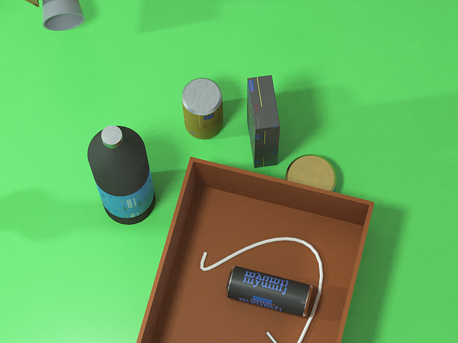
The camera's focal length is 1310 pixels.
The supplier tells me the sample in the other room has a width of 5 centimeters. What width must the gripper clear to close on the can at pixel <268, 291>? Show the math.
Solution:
Distance from the camera ~ 208.4 cm
Opposite edges: (264, 306), (272, 275)
Span in the image = sqrt((272 - 264)**2 + (306 - 275)**2) = 32 px
Physical span = distance from the camera * span in the image / focal length = 208.4 * 32 / 1310 = 5.1 cm
